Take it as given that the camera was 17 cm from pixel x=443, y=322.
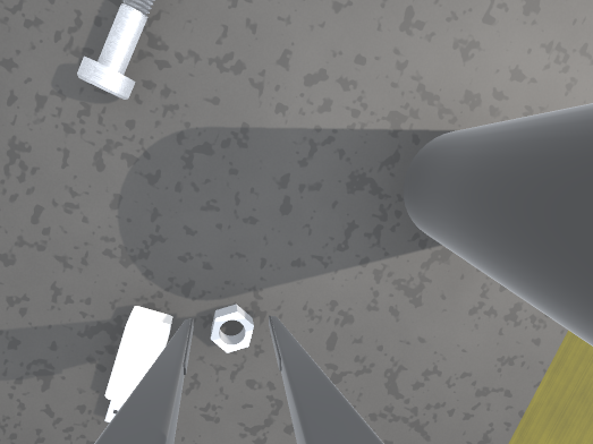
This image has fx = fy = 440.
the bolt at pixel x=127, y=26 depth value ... 12 cm.
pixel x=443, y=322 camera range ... 17 cm.
